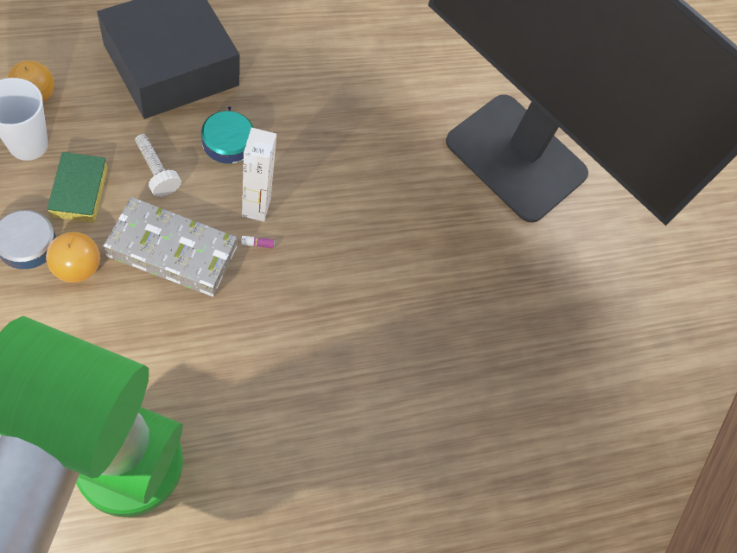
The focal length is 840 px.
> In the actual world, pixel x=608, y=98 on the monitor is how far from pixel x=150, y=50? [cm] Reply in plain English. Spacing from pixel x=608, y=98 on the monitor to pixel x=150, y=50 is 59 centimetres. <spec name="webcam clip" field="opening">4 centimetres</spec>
59 centimeters
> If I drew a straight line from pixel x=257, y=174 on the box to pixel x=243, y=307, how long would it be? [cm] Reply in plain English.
17 centimeters
